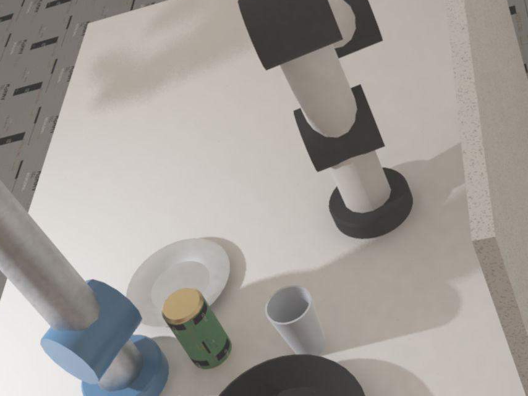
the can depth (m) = 1.5
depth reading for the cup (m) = 1.5
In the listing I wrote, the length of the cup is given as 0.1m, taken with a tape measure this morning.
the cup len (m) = 0.1
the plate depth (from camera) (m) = 1.7
